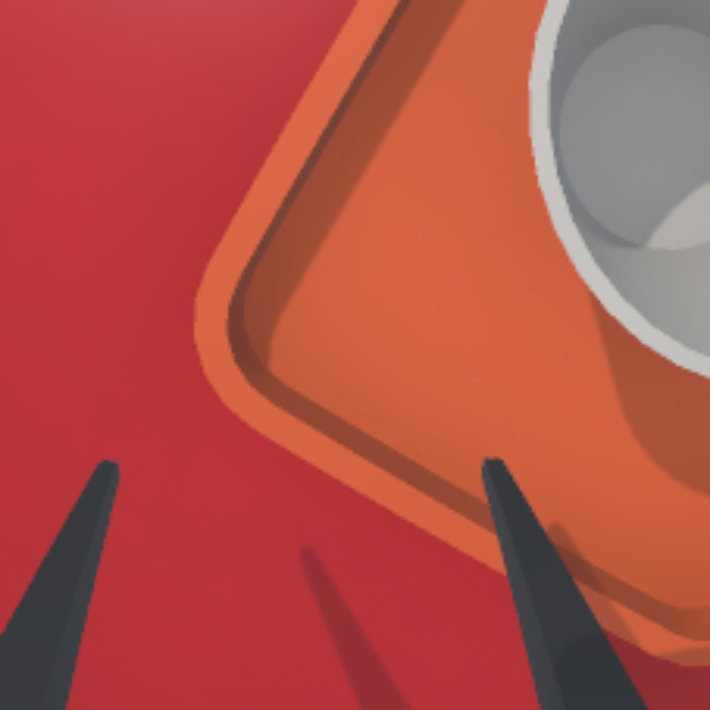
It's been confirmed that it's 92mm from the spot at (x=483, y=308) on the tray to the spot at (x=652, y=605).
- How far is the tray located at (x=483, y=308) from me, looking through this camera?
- The depth of the tray located at (x=483, y=308) is 199mm.
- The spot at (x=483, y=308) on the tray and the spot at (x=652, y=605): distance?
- The distance from the spot at (x=483, y=308) on the tray to the spot at (x=652, y=605) is 92mm.
